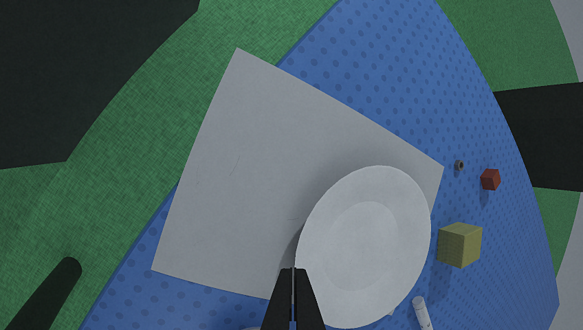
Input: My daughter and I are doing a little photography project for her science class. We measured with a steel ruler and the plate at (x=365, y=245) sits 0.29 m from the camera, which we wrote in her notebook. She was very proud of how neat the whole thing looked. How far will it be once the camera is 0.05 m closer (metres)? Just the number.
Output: 0.24
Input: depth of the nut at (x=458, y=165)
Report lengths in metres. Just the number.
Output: 0.34
